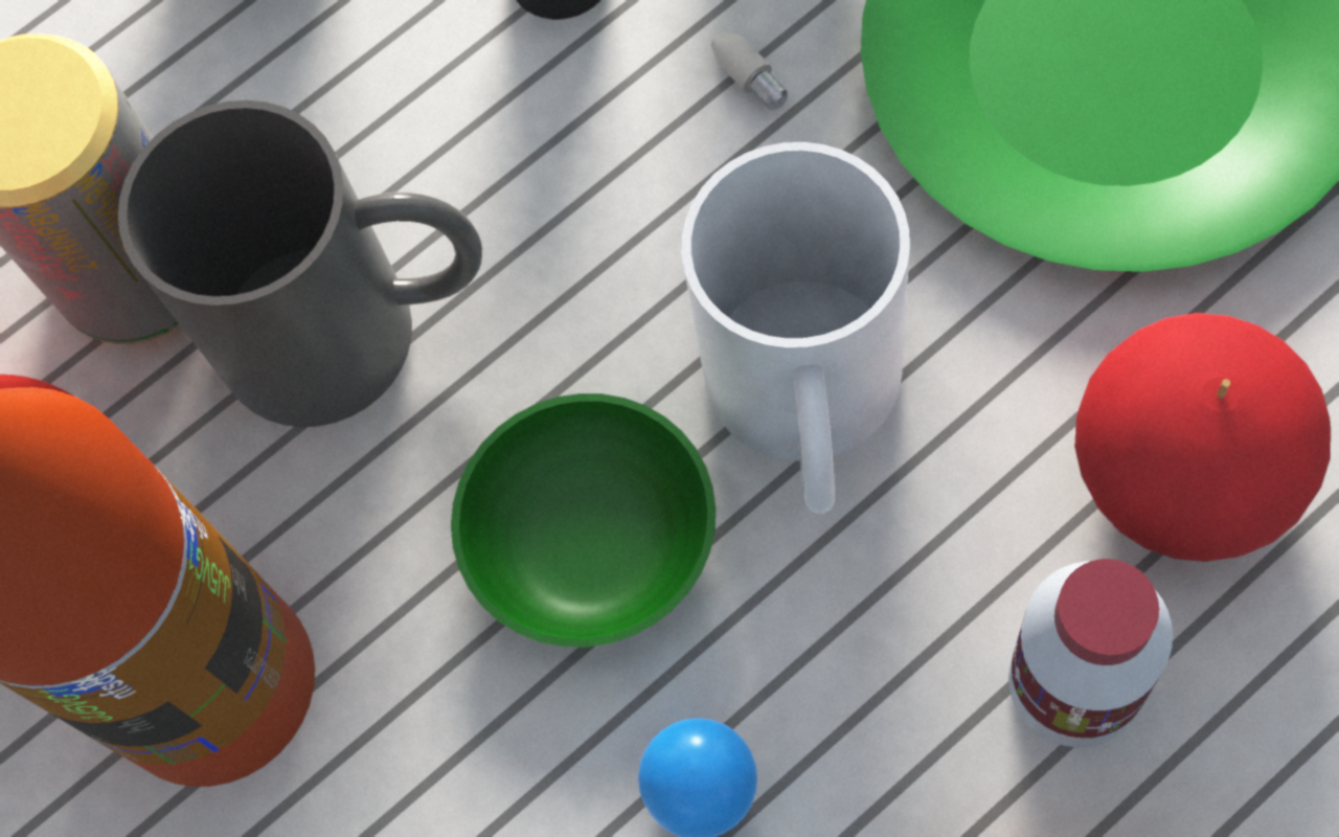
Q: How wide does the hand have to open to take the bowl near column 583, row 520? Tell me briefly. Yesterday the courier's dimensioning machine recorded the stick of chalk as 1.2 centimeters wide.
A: Close to 9.3 centimeters.
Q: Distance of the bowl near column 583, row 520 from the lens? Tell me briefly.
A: It's roughly 71.8 centimeters from the lens.
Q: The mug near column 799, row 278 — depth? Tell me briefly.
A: That's 74.3 centimeters.
